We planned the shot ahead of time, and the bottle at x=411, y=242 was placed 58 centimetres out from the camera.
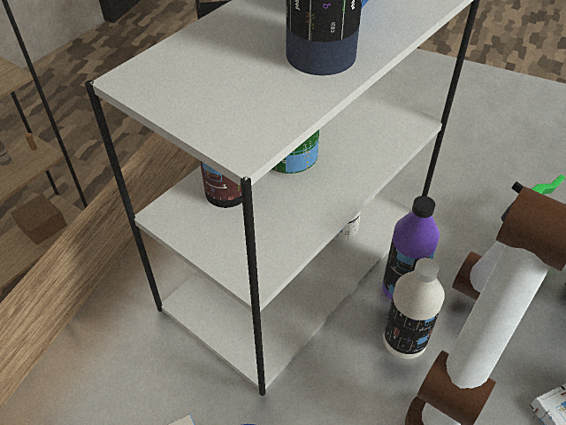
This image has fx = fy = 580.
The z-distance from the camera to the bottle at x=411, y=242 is 58 centimetres.
